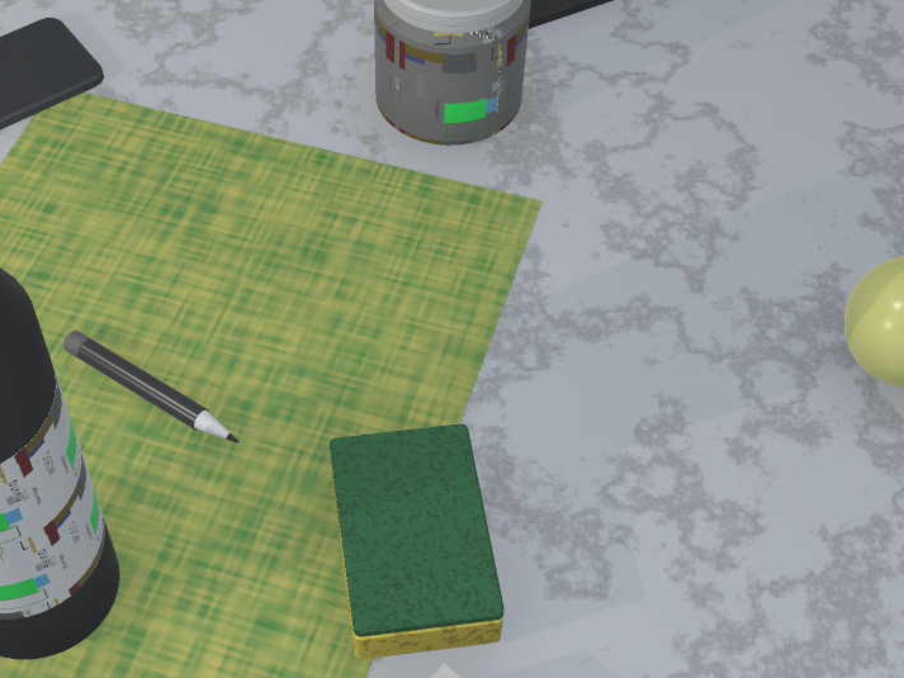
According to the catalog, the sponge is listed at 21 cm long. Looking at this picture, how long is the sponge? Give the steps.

Real size = 21.0 cm (your figure)
So the length is 21.0 cm.
